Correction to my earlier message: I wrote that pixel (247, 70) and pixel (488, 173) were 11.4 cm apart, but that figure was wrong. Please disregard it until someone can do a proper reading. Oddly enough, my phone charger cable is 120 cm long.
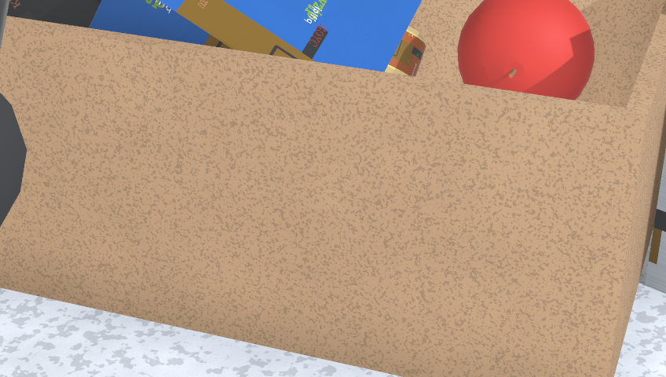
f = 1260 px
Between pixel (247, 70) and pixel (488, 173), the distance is 13.1 cm.
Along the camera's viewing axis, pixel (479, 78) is 76.4 cm out.
